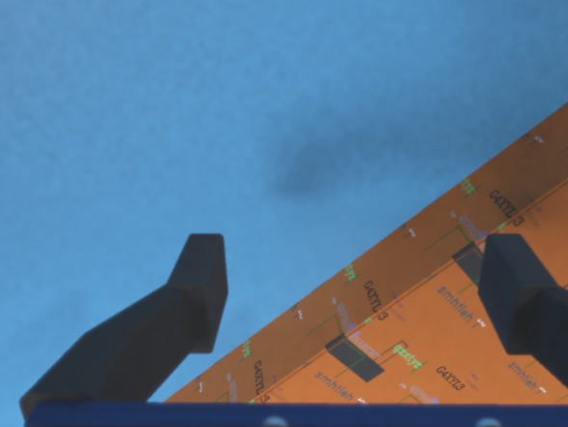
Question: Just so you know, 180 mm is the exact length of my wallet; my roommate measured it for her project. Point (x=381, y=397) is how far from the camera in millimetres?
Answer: ~217 mm

